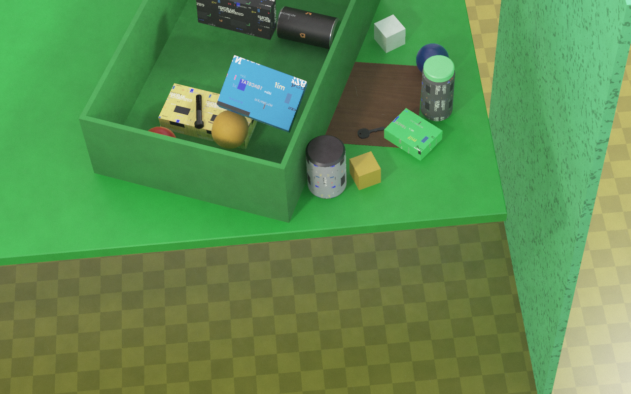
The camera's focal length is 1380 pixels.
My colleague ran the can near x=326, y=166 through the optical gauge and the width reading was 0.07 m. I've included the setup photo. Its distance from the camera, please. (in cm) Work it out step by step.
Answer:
Real size = 7.0 cm (from the question)
Opposite edges: (306, 167), (345, 165)
Size in the image = √((345 - 306)² + (167 - 165)²) = 39 px
Distance from the camera = focal length · real size / size in the image = 1380 · 7.0 / 39 = 247.7 cm
